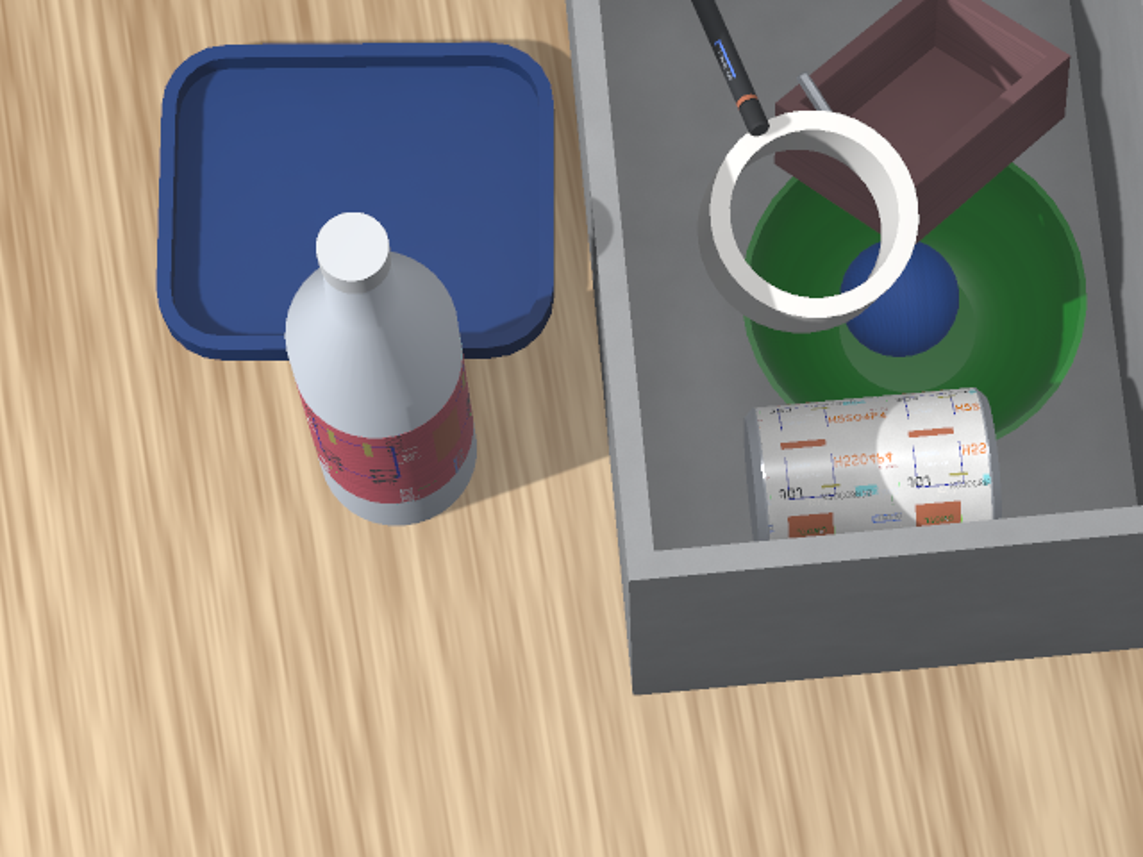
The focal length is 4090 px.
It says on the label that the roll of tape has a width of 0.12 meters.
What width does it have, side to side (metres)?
0.12 meters
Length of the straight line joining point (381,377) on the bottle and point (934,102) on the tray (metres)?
0.41 meters
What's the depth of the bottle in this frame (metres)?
2.1 meters
